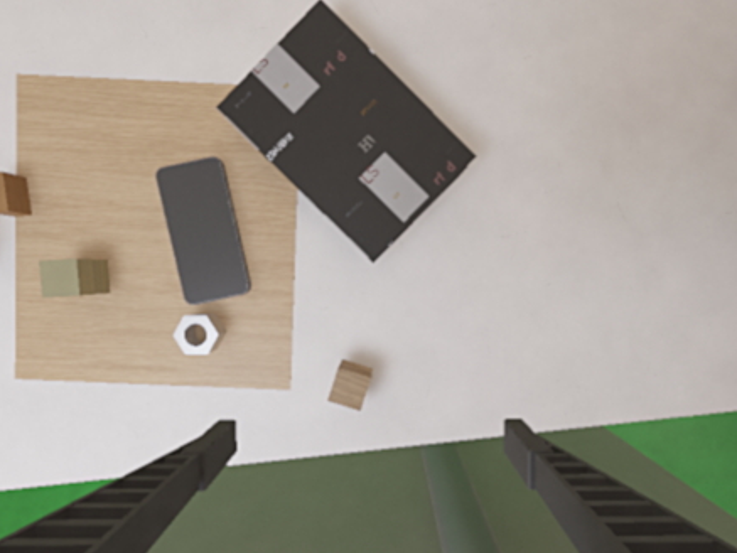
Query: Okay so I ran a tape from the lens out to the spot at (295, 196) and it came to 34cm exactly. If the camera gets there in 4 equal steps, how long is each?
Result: 8.5cm.
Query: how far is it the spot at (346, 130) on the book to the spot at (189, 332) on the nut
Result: 24.8cm.
